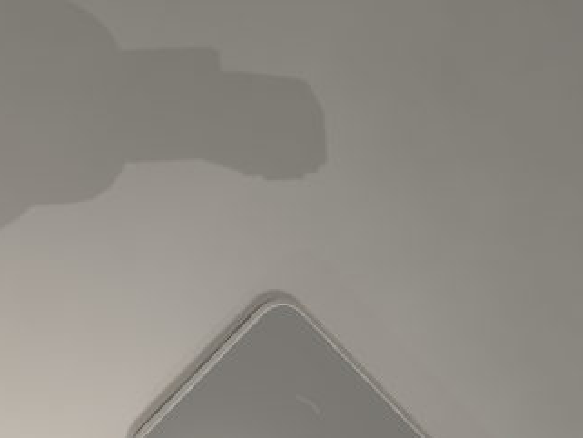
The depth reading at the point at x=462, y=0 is 0.276 metres.
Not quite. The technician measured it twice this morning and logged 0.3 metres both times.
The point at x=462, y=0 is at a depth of 0.3 metres.
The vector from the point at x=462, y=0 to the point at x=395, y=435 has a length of 0.167 metres.
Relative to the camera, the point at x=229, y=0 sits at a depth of 0.278 metres.
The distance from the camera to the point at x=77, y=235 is 0.258 metres.
